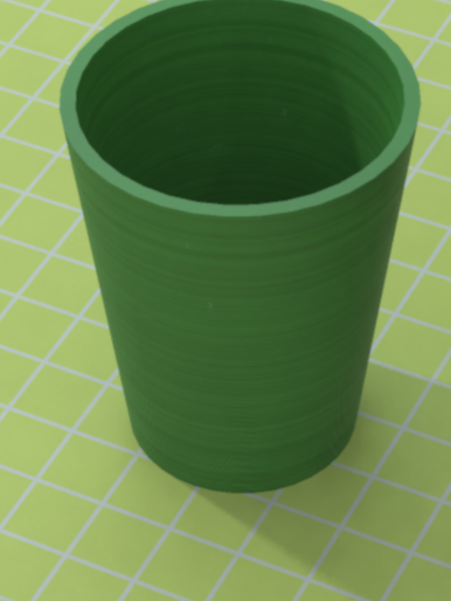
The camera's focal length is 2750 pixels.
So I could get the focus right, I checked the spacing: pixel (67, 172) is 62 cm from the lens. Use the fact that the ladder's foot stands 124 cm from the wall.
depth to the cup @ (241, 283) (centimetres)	50
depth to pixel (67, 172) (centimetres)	62
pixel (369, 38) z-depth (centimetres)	52
